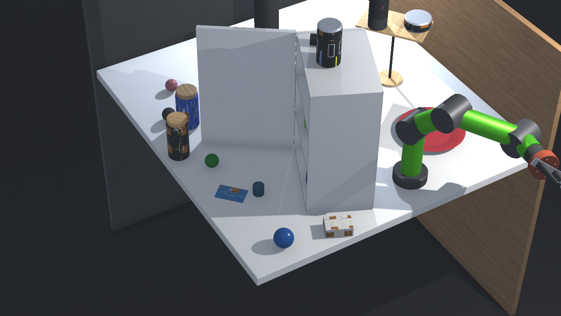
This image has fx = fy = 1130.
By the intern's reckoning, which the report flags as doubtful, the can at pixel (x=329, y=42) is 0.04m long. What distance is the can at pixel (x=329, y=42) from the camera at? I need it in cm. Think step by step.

Physical size ≈ 13.3 cm
Edge pixels: (328, 68), (330, 17)
Size in pixels = √((330 − 328)² + (68 − 17)²) = 51 px
Distance = focal length × physical size / size in pixels = 1130 × 13.3 / 51 = 294.7 cm
